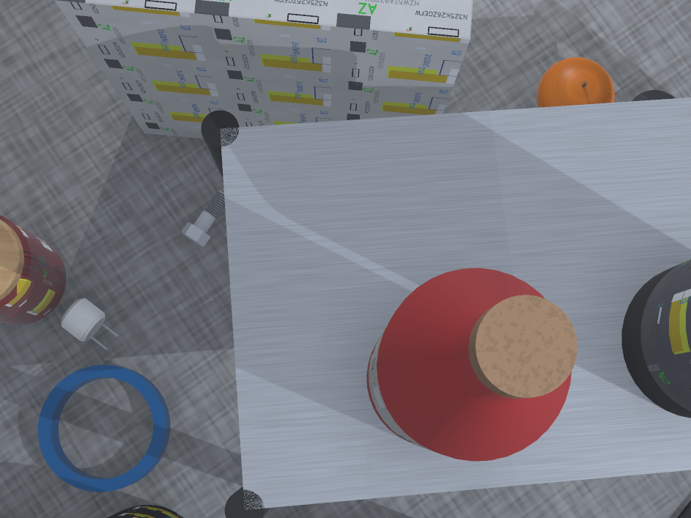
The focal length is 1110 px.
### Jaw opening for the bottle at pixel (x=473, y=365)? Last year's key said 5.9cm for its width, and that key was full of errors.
Approximately 7.4cm

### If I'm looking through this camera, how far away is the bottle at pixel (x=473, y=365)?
Approximately 33.7cm

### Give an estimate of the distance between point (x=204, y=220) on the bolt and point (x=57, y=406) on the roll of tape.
Approximately 17.9cm

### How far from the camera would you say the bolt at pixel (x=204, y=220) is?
Approximately 86.9cm

